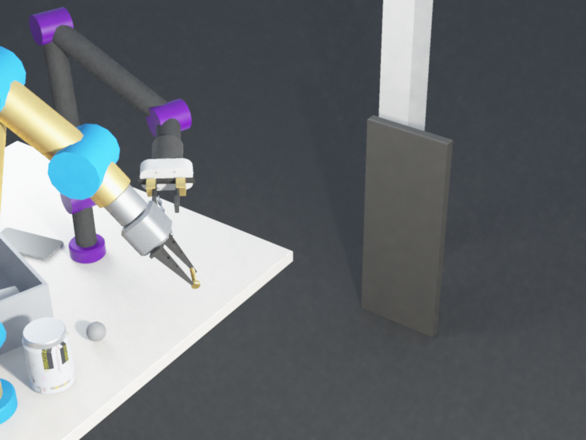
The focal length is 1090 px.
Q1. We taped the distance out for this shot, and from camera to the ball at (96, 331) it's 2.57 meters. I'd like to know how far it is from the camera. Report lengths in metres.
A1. 2.57 meters

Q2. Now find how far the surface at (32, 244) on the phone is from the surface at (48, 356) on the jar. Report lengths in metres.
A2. 0.62 meters

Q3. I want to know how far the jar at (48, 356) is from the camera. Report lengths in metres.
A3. 2.38 meters

